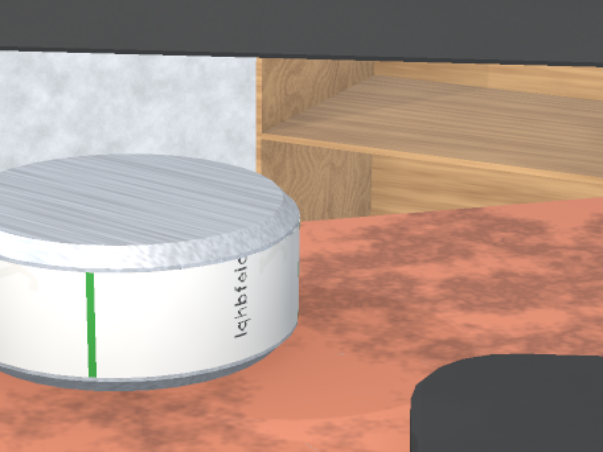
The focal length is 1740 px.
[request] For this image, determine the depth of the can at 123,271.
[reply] 15.1 inches from the camera.
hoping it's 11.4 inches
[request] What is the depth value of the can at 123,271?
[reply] Approximately 15.1 inches.
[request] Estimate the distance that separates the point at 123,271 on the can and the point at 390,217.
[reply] My estimate is 6.2 inches.
